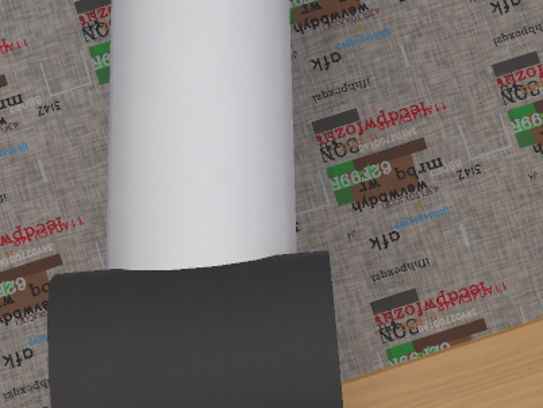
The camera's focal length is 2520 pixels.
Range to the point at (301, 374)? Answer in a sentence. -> Relative to the camera, the point at (301, 374) sits at a depth of 744 millimetres.
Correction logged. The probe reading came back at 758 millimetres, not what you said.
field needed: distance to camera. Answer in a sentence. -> Seen from the camera, the point at (301, 374) lies at a depth of 758 millimetres.
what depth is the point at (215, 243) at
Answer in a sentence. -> The z-distance from the camera to the point at (215, 243) is 791 millimetres.
